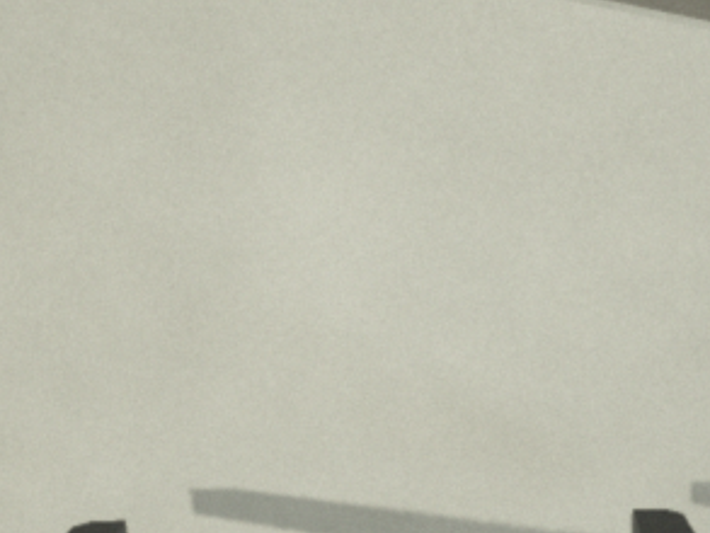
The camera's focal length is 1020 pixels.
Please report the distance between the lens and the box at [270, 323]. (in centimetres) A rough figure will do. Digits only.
13
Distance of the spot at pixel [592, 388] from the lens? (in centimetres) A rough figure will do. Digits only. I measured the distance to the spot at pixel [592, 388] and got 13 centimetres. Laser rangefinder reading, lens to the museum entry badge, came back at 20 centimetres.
13
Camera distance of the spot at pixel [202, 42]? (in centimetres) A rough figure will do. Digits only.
12
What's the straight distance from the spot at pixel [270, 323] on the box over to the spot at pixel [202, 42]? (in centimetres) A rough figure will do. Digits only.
4
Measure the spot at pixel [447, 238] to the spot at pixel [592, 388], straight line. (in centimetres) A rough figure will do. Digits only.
3
